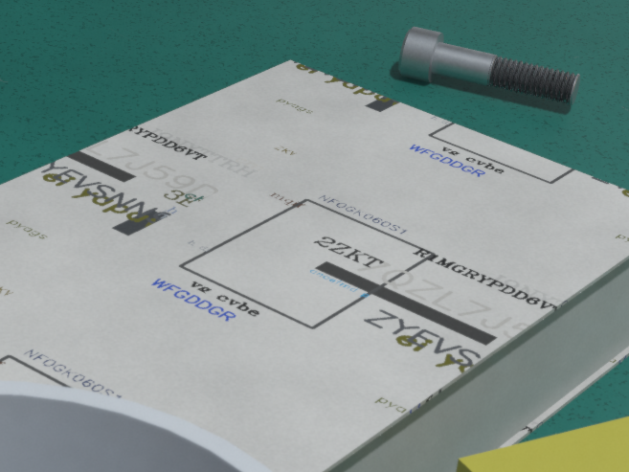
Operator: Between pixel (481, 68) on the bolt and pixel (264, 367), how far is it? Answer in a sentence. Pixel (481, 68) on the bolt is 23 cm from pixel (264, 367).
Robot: The Euclidean distance from pixel (481, 68) on the bolt to pixel (264, 367) measures 23 cm.
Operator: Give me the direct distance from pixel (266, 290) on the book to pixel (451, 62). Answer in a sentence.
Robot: The straight-line distance between pixel (266, 290) on the book and pixel (451, 62) is 20.1 cm.
